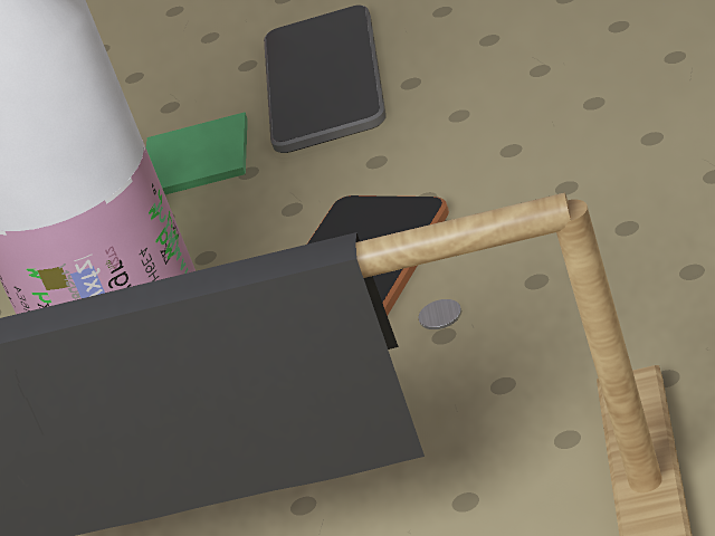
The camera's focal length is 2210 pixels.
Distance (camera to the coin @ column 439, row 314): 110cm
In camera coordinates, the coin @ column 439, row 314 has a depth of 110cm.
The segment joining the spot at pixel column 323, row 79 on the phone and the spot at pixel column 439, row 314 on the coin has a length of 25.6cm.
